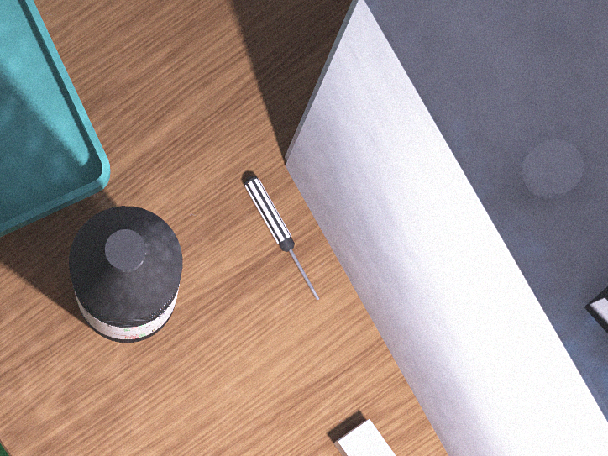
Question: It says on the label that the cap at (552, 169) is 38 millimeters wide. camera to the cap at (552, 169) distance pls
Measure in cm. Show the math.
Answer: Actual span ~ 3.8 cm (given)
Opposite edges: (528, 188), (576, 149)
Span in pixels = sqrt((576 - 528)**2 + (188 - 149)**2) = 62 px
Focal length ~ 2060 px
Distance = focal length * actual span / span in pixels = 2060 * 3.8 / 62 = 126.3 cm
